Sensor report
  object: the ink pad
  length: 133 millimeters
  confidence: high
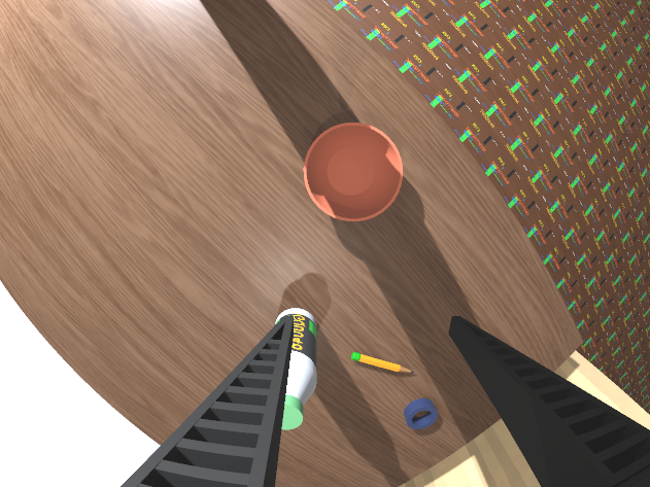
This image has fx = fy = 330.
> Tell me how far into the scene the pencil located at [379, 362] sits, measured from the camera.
Roughly 401 millimeters
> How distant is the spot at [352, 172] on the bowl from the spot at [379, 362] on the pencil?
Roughly 241 millimeters
